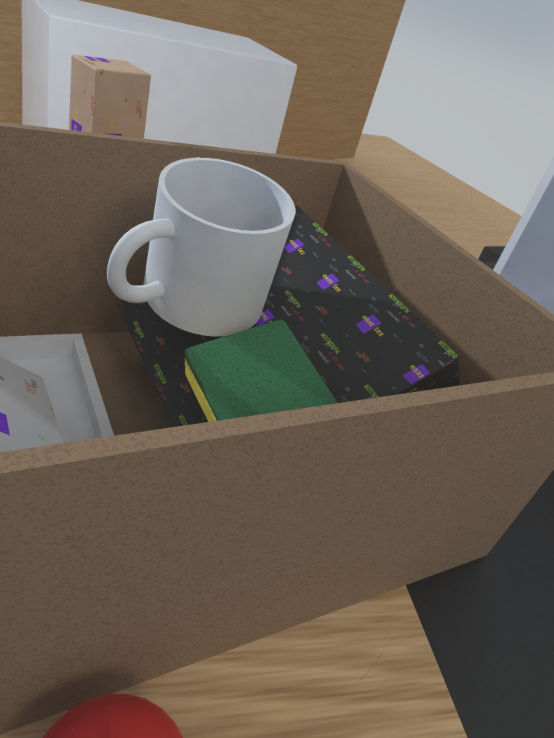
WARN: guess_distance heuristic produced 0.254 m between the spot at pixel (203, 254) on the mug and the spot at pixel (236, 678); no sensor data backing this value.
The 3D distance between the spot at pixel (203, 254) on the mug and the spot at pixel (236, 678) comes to 0.226 m.
